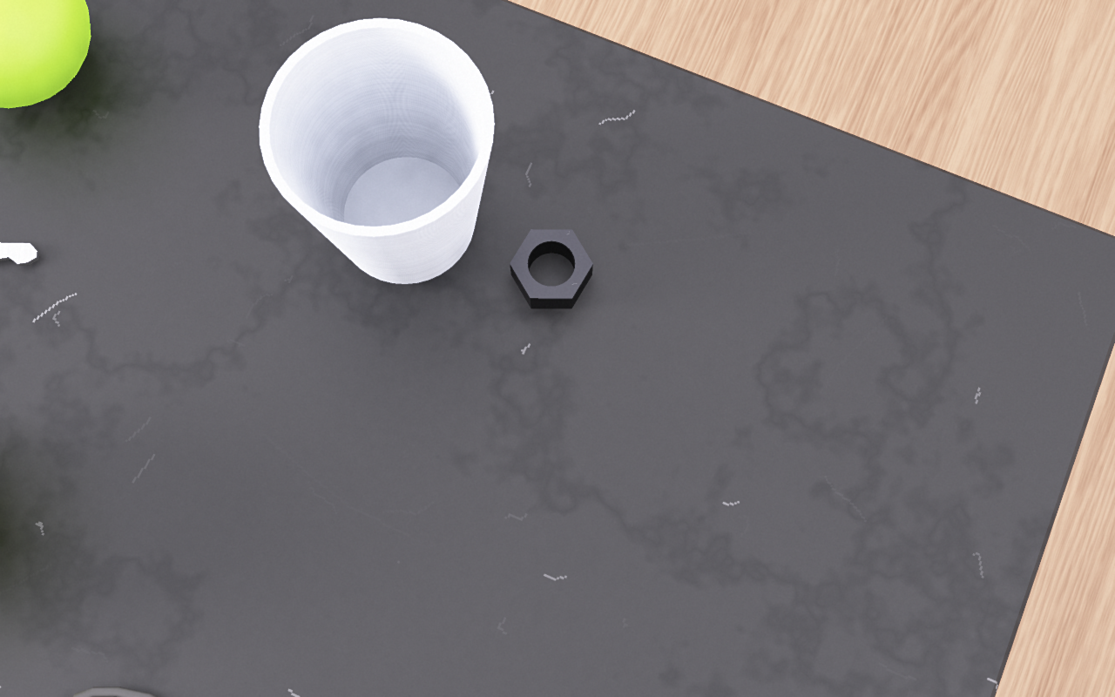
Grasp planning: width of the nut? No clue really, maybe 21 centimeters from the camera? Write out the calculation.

Depth ≈ 48.6 cm
Edges: (510, 268), (591, 268)
Size in the image = 591 - 510 = 81 px
Focal length ≈ 1370 px
Real size = depth * size in the image / focal length = 48.6 * 81 / 1370 = 2.9 cm
